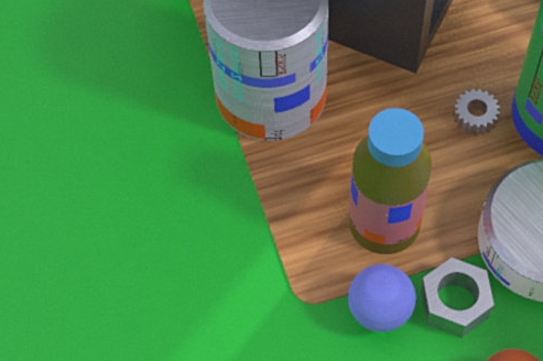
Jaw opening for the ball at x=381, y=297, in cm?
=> 3.8 centimeters
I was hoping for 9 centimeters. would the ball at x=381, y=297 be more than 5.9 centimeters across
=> No
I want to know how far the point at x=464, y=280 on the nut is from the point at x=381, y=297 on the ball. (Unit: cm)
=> 6.4 centimeters
